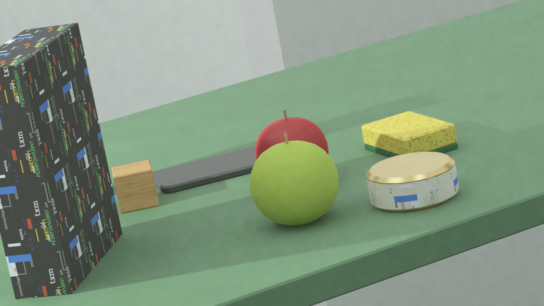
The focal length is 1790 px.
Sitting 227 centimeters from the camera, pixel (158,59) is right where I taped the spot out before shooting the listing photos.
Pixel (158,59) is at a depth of 227 centimeters.
